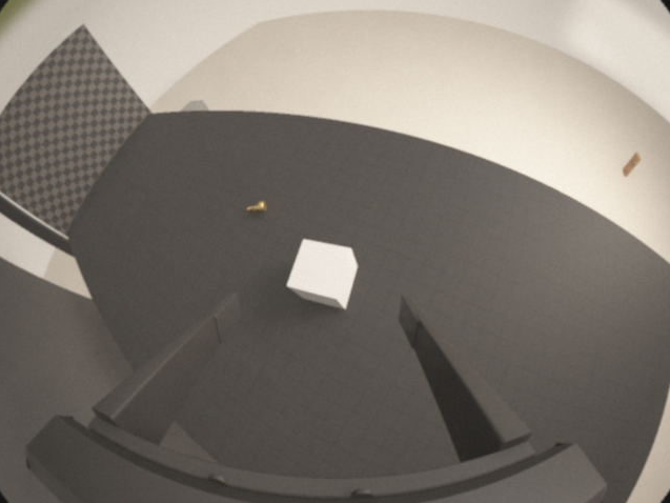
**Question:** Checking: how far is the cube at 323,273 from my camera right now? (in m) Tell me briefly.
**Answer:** Somewhere near 0.253m.

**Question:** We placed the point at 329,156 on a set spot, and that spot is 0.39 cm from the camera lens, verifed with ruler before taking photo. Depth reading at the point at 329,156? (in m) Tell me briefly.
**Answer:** That 0.39 cm doesn't fit this picture. I'd estimate 0.388m.

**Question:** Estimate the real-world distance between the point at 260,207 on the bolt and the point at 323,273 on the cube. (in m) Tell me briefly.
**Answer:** Looks like 0.165m.

